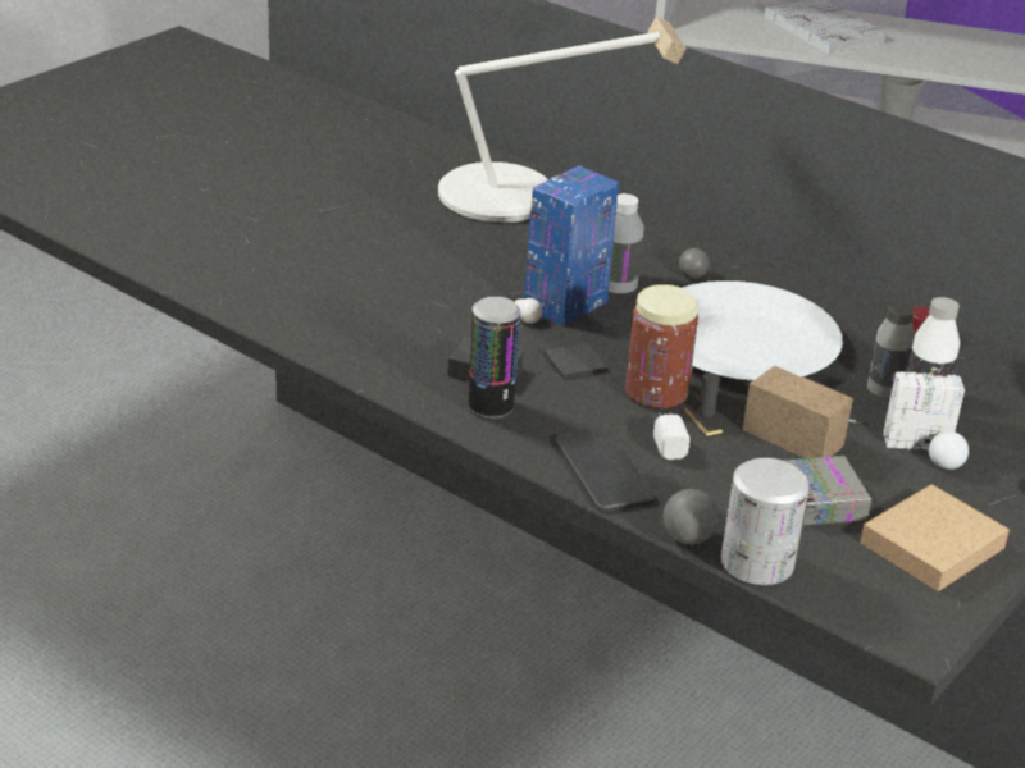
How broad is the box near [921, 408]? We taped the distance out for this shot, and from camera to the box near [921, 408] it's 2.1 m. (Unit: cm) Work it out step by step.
Distance = 210.0 cm (from the question)
Endpoints: (889, 409), (957, 414)
Apparent size = √((957 − 889)² + (414 − 409)²) = 68 px
Focal length ≈ 1730 px
Physical size = distance × apparent size ÷ focal length = 210.0 × 68 ÷ 1730 = 8.3 cm
